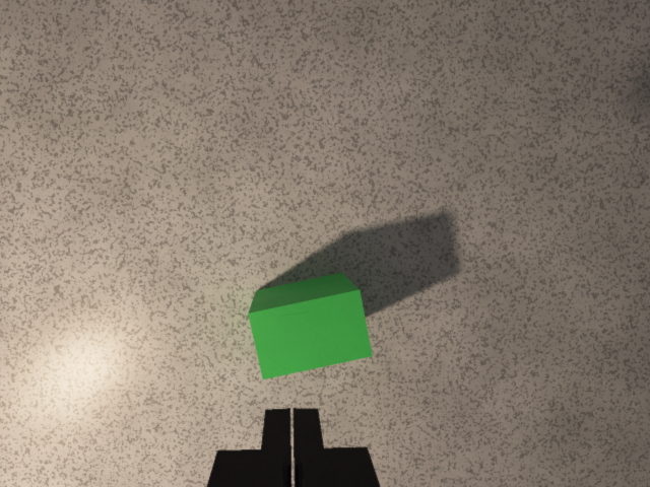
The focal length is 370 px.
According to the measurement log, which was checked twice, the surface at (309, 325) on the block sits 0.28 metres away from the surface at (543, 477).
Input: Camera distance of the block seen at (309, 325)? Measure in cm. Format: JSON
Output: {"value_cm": 23.9}
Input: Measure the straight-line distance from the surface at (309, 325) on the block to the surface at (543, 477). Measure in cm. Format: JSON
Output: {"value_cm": 28}
